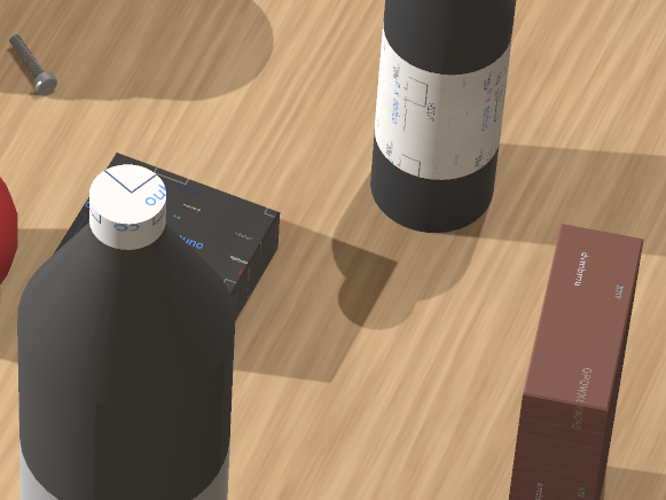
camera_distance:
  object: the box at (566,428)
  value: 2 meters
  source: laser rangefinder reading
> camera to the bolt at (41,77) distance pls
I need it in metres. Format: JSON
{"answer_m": 2.33}
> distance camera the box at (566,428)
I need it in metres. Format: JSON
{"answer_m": 2}
